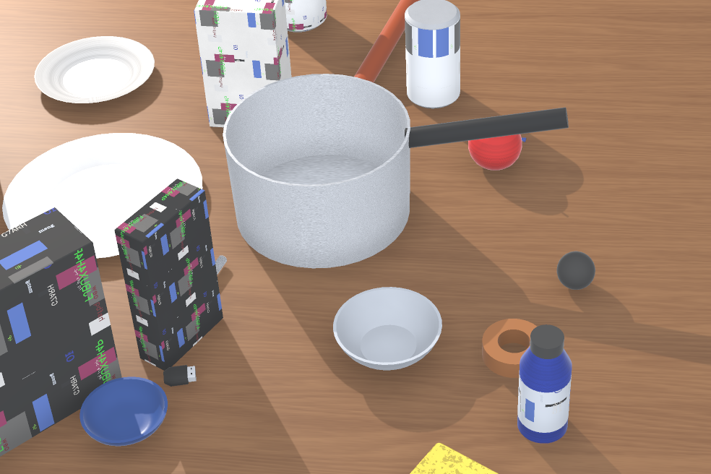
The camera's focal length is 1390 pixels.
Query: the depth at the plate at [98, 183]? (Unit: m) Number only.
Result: 1.59
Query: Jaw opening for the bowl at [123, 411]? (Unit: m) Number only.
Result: 0.08
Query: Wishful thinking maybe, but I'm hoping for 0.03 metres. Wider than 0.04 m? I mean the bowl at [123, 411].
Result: yes
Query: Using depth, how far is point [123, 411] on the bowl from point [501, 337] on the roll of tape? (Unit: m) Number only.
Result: 0.37
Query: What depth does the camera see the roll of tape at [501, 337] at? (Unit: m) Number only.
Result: 1.37
